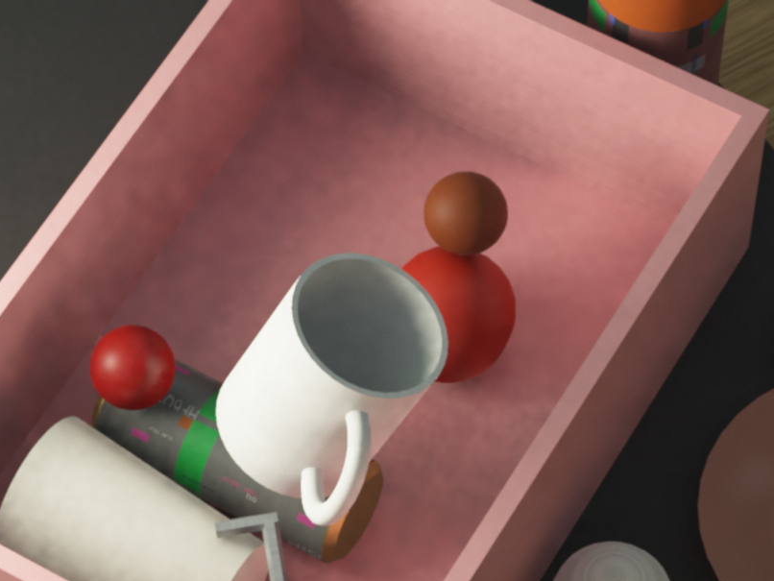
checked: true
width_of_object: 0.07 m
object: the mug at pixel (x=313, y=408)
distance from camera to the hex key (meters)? 1.5 m
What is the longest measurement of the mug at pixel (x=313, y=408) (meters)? 0.11 m
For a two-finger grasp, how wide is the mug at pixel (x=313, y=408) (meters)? 0.07 m
